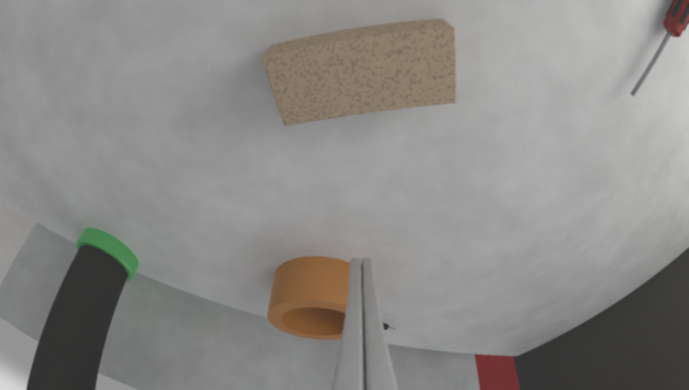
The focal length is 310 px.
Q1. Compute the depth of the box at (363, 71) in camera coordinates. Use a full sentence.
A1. The box at (363, 71) has a depth from the camera of 14.4 centimeters.

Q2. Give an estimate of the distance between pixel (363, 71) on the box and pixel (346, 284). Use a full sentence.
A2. A string stretched from pixel (363, 71) on the box to pixel (346, 284) would measure 19.8 centimeters.

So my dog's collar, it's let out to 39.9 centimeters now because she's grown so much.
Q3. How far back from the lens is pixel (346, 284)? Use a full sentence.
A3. The range from the camera to pixel (346, 284) is 28 centimeters.

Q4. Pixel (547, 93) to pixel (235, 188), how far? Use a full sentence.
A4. The segment joining pixel (547, 93) and pixel (235, 188) has a length of 23.8 centimeters.

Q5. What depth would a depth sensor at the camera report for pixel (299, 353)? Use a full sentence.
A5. Pixel (299, 353) has a depth from the camera of 53.5 centimeters.

